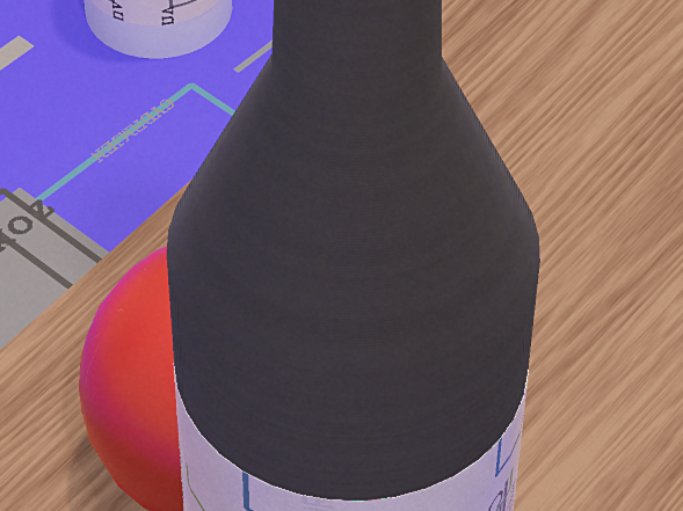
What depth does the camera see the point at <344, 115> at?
Around 440 millimeters

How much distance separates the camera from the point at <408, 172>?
Around 448 millimeters

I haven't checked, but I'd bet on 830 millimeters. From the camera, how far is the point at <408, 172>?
Around 448 millimeters

